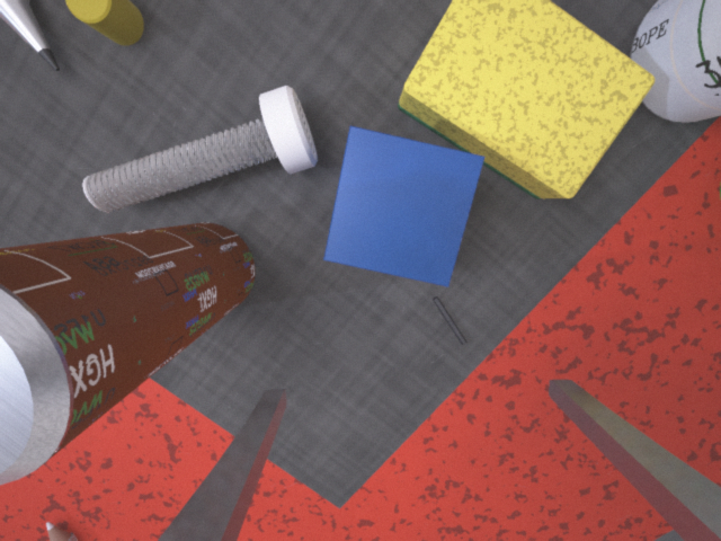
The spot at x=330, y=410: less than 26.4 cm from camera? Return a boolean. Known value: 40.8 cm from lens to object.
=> False
